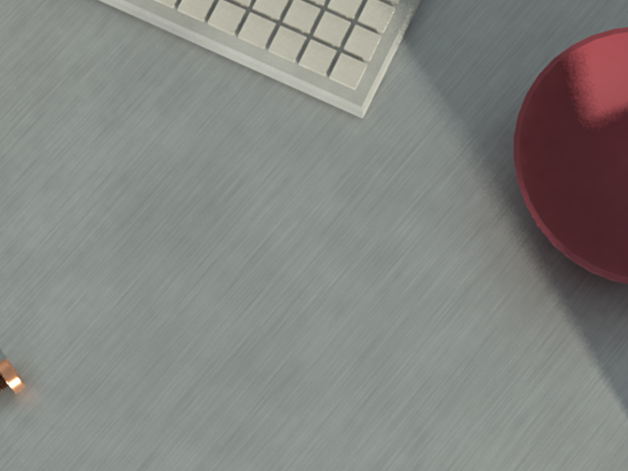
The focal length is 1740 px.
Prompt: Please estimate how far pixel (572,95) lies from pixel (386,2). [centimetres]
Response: Just about 11.9 cm.

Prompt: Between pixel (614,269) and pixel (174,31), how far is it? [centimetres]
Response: It's about 28.3 cm.

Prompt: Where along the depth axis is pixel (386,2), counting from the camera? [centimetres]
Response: Depth: 99.1 cm.

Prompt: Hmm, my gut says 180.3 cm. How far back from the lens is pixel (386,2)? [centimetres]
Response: Roughly 99.1 cm from the viewpoint.

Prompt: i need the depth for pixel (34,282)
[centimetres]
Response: Close to 96 cm.

